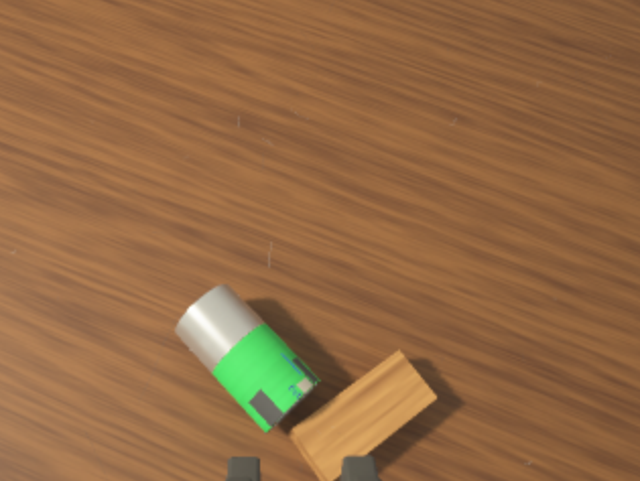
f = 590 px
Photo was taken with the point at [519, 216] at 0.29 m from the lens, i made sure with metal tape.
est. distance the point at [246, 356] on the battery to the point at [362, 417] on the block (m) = 0.05
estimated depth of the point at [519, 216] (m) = 0.29
